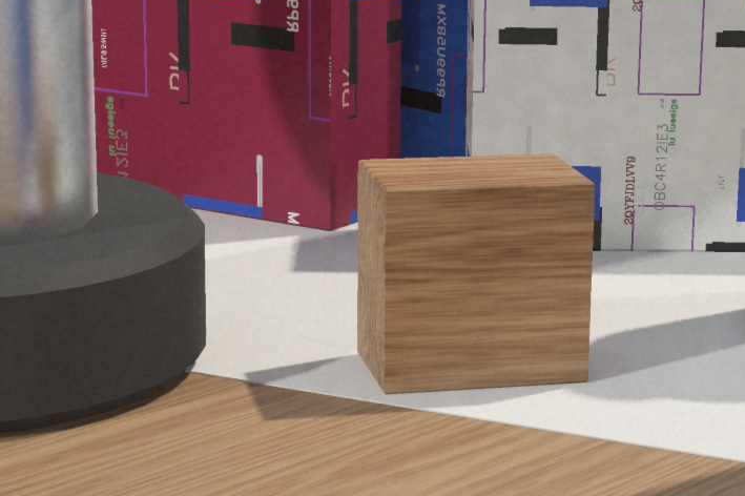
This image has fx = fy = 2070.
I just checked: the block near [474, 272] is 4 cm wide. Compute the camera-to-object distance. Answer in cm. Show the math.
Real span = 4.0 cm (as stated)
Edges: (357, 273), (591, 273)
Apparent span = 591 - 357 = 234 px
Distance = focal length * real span / apparent span = 2070 * 4.0 / 234 = 35.4 cm
